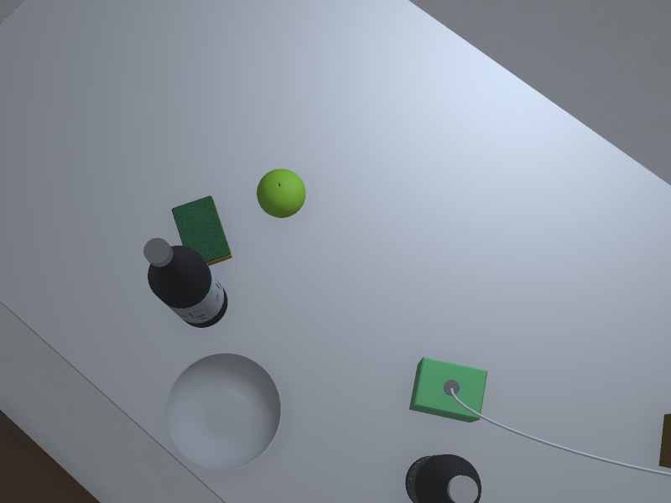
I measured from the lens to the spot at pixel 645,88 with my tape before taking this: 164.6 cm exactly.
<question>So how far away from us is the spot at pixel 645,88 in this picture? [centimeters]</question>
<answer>164.6</answer>
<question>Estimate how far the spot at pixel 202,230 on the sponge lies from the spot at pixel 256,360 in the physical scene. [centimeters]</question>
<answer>17.3</answer>
